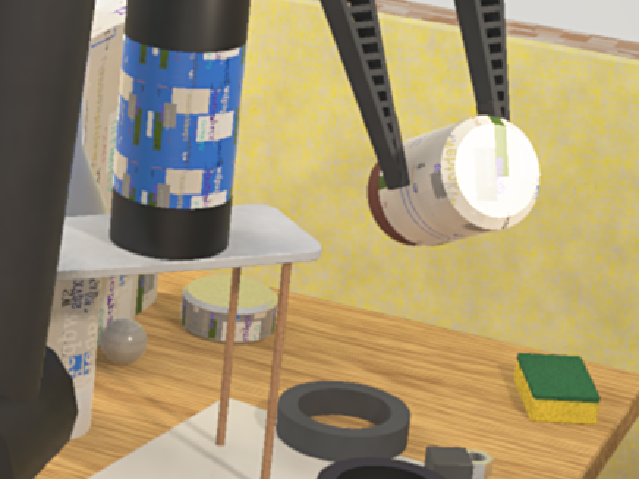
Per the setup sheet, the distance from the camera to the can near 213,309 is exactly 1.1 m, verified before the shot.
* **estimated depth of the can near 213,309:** 1.1 m
